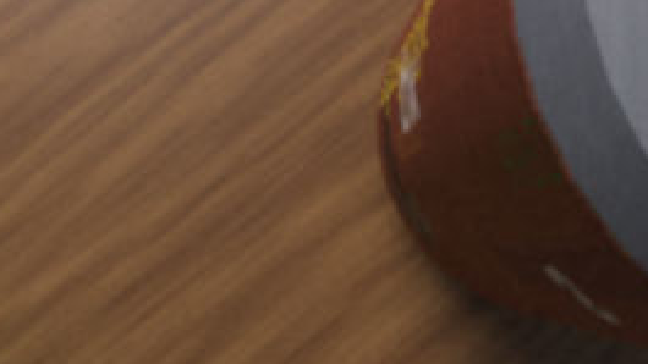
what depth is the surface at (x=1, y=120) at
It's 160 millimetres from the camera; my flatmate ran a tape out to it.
160 millimetres
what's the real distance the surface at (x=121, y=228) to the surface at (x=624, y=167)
~107 millimetres
